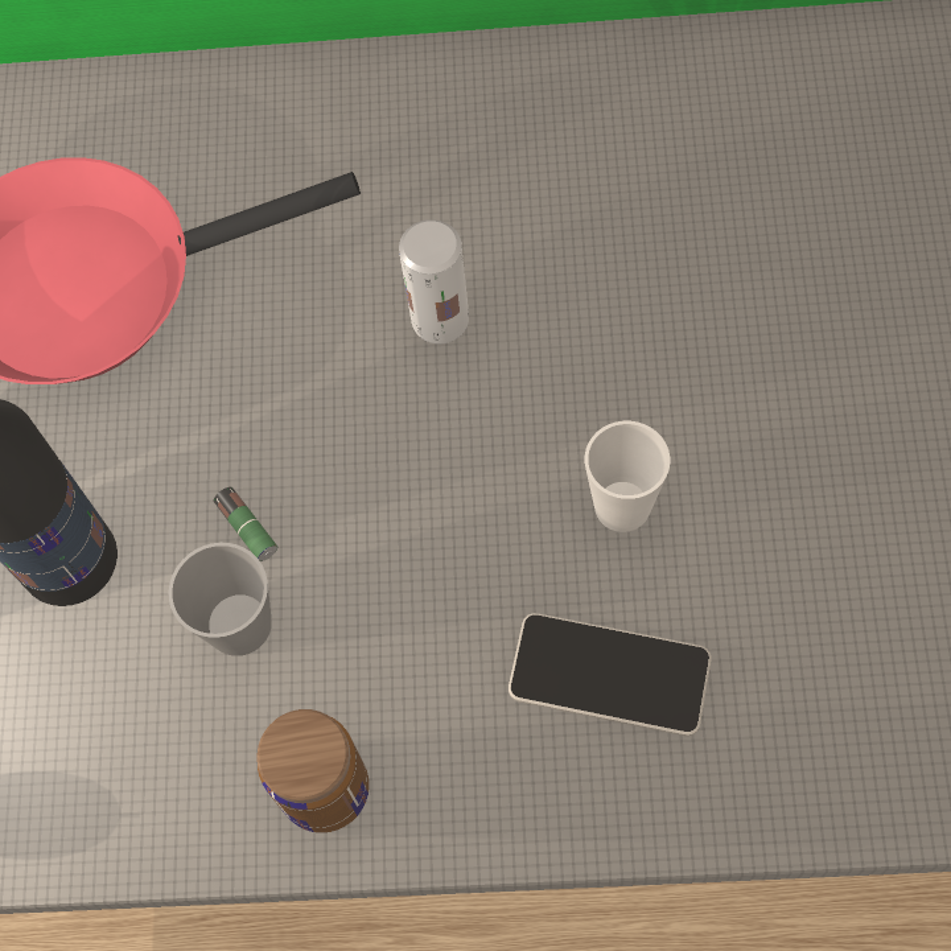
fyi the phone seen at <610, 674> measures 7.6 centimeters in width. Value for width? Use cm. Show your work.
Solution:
Real span ≈ 7.6 cm (given)
No estimate is needed, so the answer is 7.6 cm.
